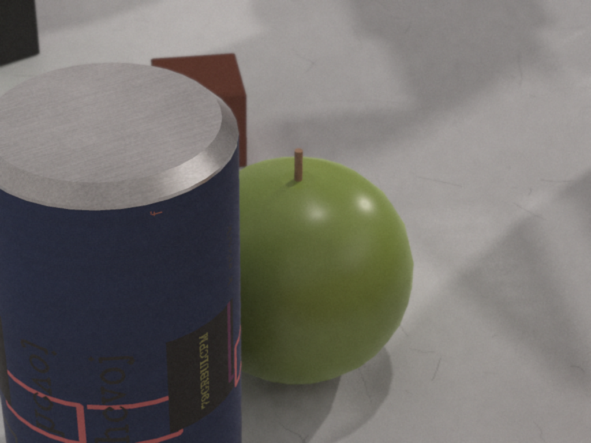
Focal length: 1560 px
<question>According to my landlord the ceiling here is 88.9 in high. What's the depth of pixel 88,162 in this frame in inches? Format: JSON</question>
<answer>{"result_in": 14.4}</answer>
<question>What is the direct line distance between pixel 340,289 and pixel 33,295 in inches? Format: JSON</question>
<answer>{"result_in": 4.1}</answer>
